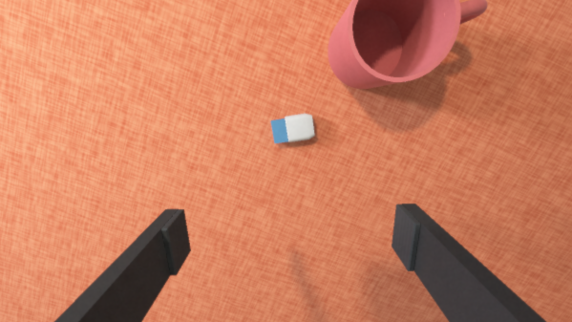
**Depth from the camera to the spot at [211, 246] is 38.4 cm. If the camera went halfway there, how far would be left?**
19.2 cm

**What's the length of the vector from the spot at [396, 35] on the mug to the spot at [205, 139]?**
28 cm

